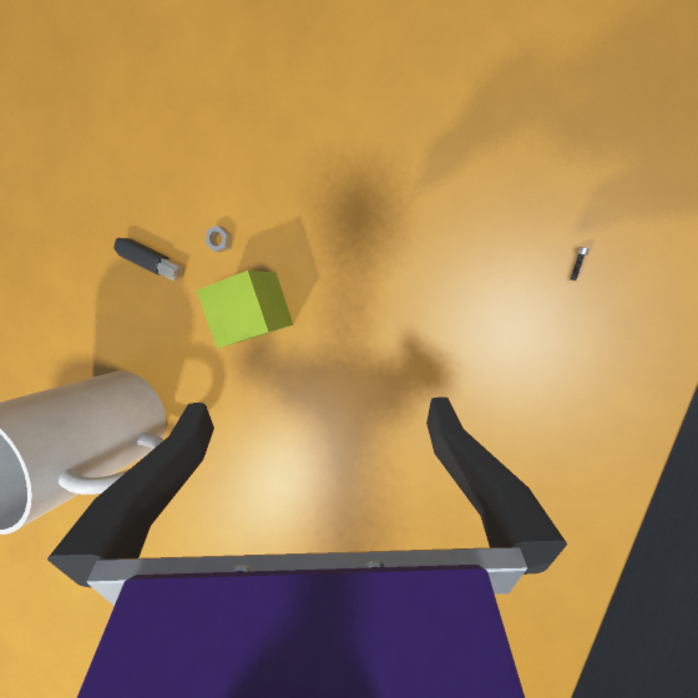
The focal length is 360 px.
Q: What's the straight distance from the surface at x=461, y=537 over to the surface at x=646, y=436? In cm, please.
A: 13.7cm
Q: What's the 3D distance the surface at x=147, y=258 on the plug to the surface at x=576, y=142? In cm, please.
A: 29.2cm
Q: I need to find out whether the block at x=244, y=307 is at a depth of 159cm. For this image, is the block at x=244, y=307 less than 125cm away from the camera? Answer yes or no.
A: yes
